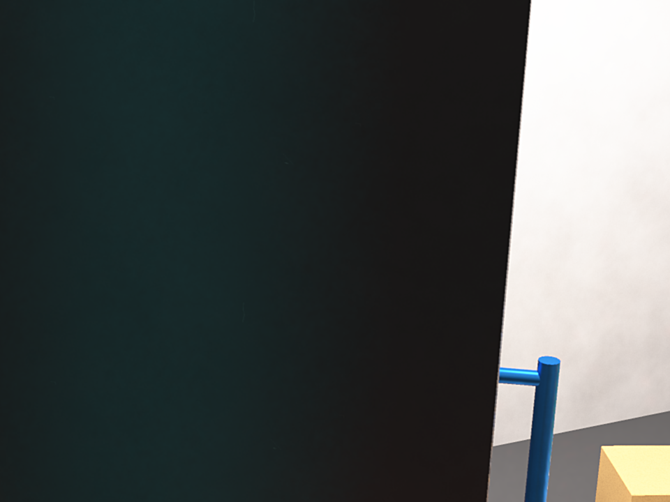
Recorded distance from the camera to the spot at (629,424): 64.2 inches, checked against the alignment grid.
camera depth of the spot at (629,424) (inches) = 64.2
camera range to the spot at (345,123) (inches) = 21.1
